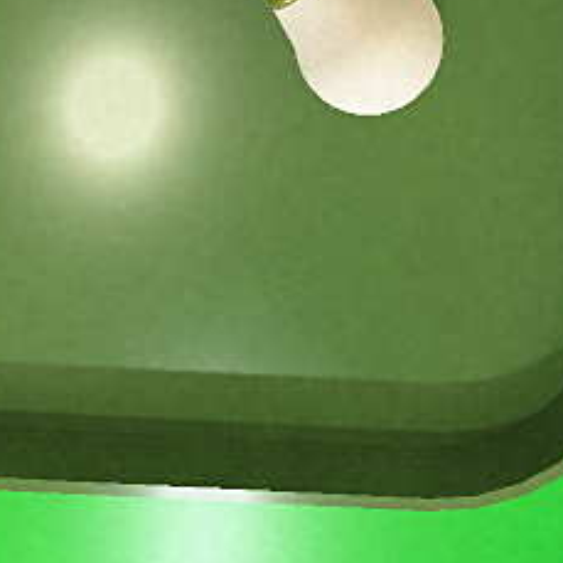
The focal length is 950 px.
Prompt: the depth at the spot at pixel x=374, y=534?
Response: 11.4 in

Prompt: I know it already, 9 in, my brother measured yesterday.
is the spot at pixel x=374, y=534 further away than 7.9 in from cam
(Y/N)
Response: Y

